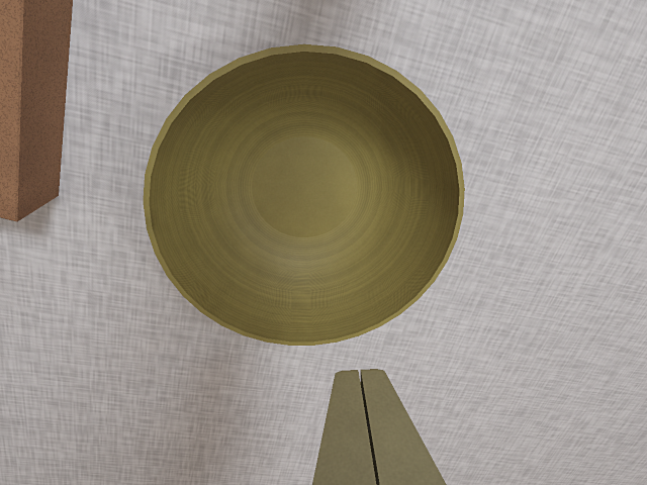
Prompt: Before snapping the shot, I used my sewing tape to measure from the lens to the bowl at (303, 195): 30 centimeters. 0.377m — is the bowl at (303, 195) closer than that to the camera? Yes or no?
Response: yes

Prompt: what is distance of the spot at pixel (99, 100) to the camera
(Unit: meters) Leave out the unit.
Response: 0.263

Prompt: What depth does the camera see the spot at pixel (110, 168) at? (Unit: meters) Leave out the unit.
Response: 0.283

